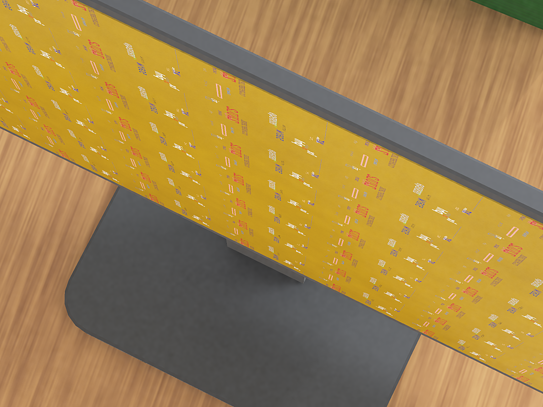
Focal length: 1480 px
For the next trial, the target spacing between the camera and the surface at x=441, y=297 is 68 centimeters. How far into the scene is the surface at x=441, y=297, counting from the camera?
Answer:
70.9 centimeters.
